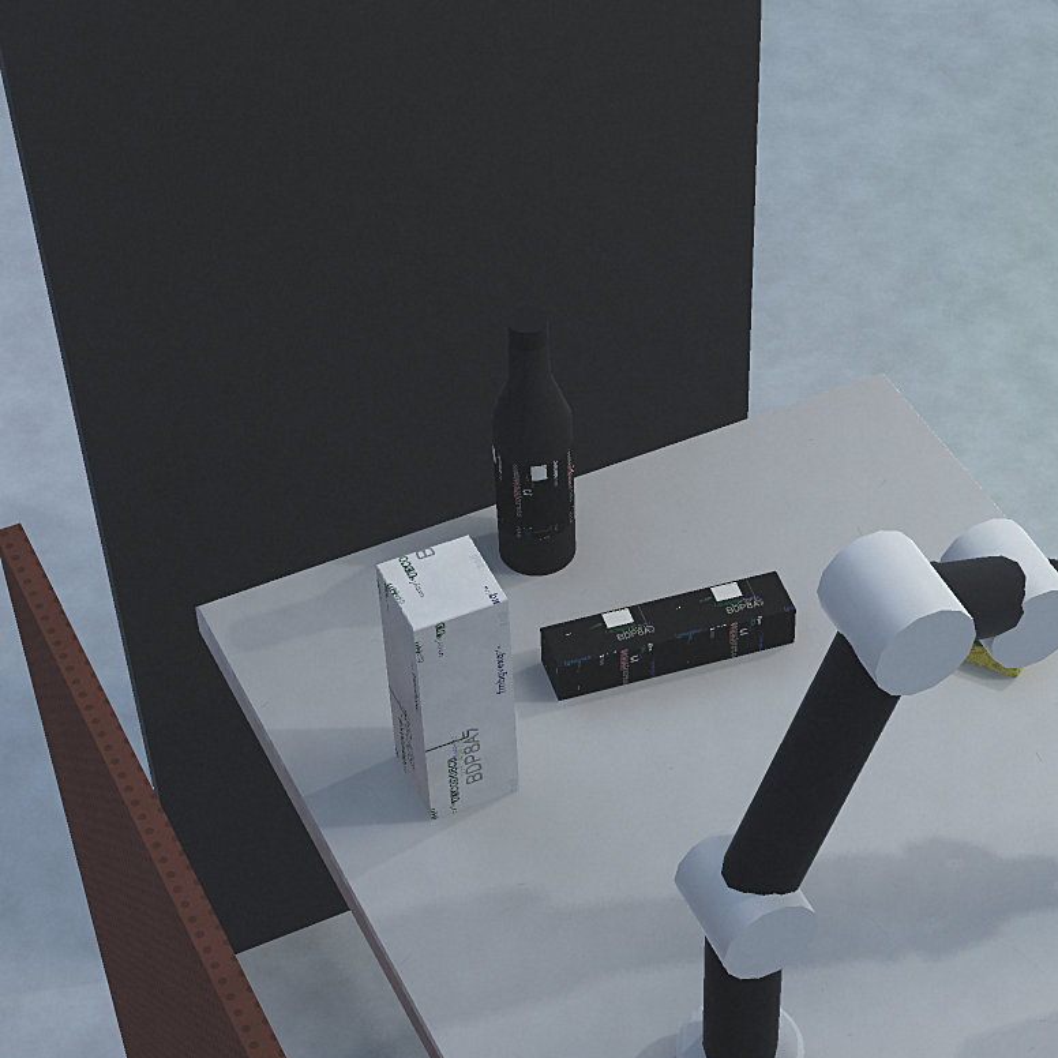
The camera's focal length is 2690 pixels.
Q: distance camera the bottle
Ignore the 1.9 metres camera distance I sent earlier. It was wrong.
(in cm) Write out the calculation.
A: Physical size ≈ 5.9 cm
Opposite edges: (492, 443), (571, 439)
Size in pixels = √((571 − 492)² + (443 − 439)²) = 79 px
Distance = focal length × physical size / size in pixels = 2690 × 5.9 / 79 = 200.9 cm
